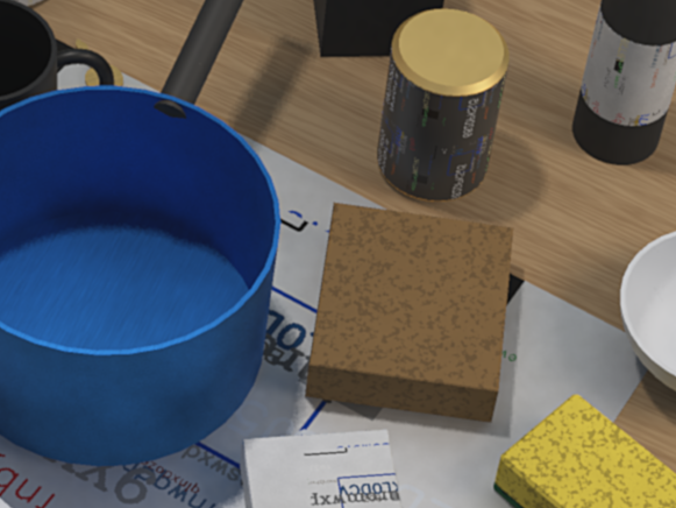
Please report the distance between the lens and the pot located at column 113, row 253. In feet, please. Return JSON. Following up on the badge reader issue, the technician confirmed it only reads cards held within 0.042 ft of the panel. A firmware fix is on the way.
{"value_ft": 4.9}
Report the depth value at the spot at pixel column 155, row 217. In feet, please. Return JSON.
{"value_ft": 5}
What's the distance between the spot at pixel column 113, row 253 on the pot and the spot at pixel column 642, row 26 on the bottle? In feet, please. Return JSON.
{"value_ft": 1.2}
